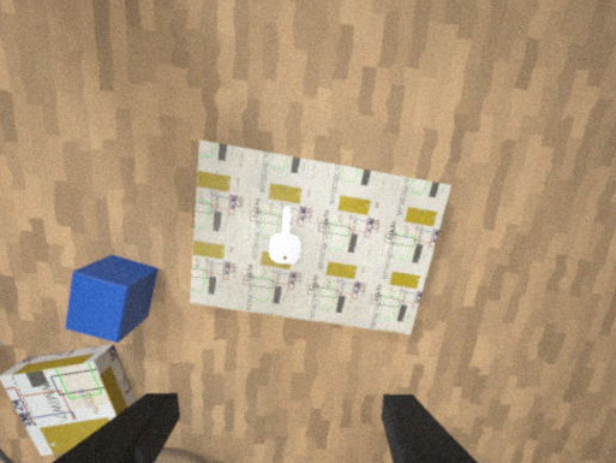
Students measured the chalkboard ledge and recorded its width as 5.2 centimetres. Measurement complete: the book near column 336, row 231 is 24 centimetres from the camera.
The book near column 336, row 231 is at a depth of 24 centimetres.
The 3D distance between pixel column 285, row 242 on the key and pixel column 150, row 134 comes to 13.2 centimetres.
